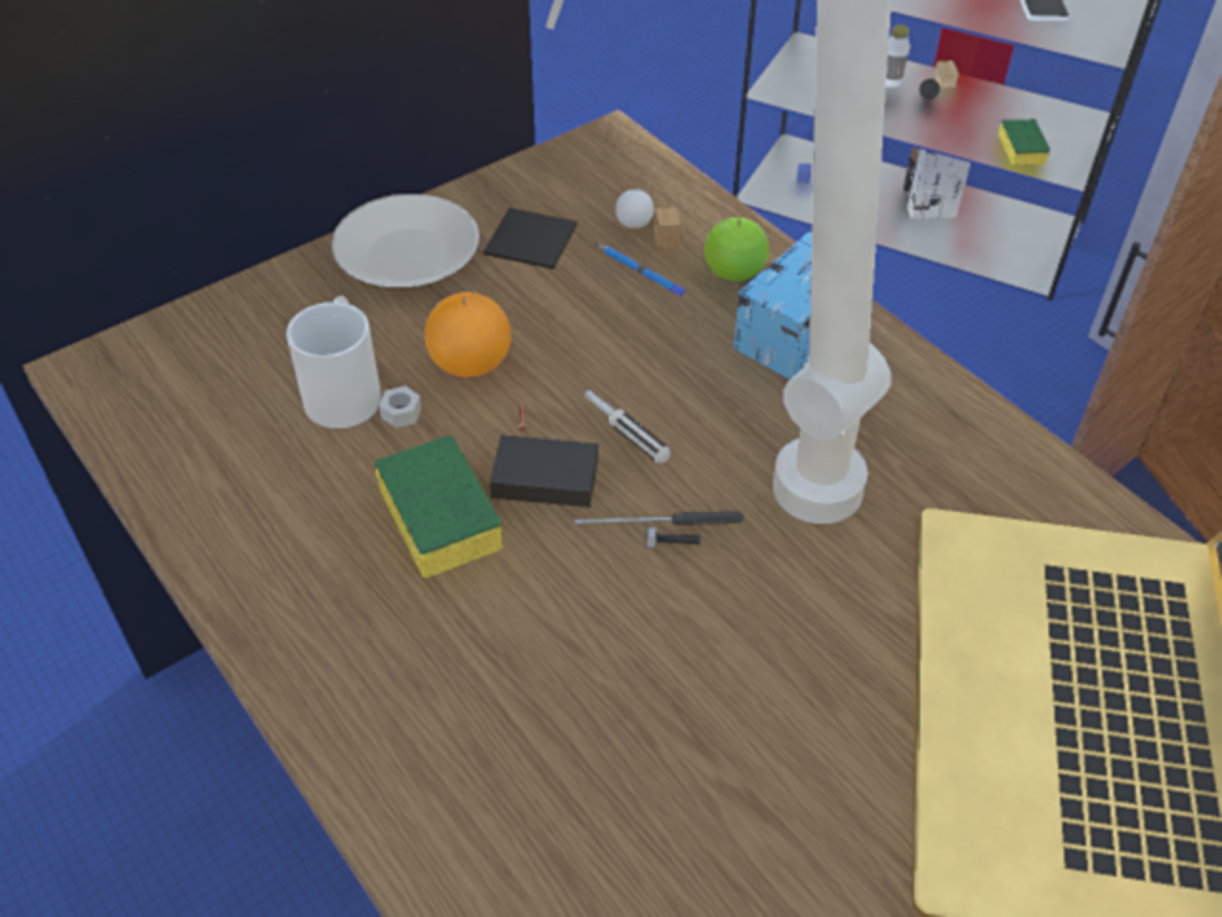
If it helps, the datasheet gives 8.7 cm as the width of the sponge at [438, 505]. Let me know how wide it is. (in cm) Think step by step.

Physical size ≈ 8.7 cm, as given
Answer: 8.7 cm
